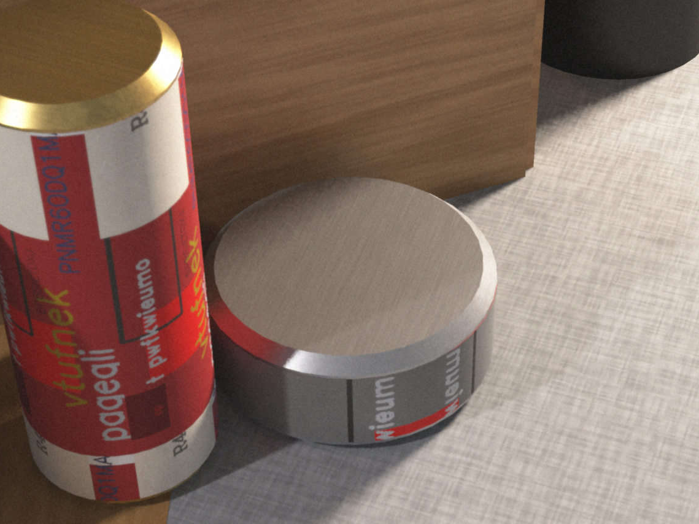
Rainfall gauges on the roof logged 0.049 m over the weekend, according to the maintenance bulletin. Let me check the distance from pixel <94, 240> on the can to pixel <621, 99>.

0.261 m

